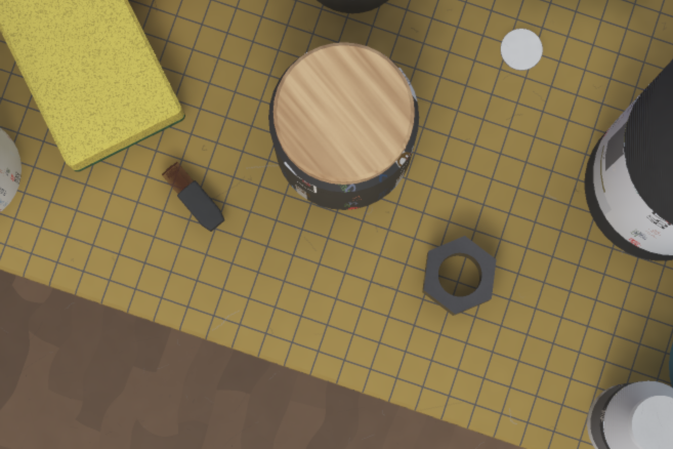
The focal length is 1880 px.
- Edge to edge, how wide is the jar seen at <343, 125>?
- approximately 3.1 inches
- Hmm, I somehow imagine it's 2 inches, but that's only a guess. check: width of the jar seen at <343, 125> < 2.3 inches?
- no
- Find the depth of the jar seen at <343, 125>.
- approximately 38.3 inches
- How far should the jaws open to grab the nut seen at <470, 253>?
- approximately 1.5 inches
